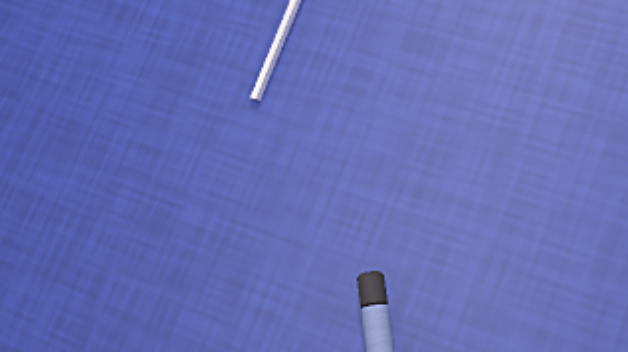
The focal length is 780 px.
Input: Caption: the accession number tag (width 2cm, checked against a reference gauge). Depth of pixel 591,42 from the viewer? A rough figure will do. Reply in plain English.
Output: Estimated at 28cm.
